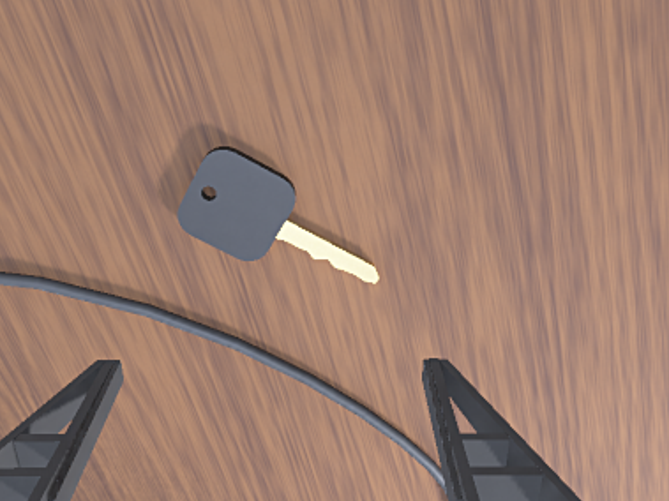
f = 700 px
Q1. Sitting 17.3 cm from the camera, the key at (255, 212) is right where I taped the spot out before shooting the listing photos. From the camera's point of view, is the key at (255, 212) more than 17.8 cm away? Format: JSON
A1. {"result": false}

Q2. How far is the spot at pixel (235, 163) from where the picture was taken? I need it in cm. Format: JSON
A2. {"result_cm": 16.8}

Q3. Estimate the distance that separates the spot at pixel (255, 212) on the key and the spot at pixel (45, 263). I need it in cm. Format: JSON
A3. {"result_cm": 5.9}

